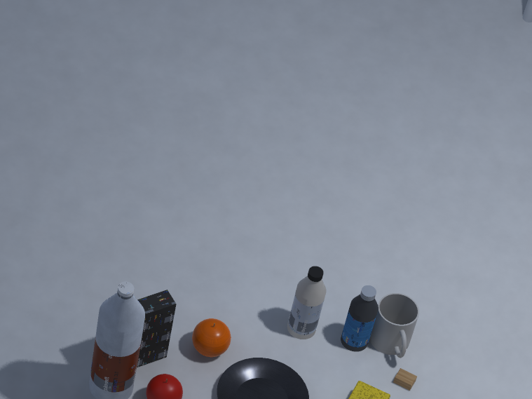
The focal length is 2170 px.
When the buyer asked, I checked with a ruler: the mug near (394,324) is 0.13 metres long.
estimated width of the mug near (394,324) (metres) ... 0.08
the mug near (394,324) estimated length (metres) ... 0.13
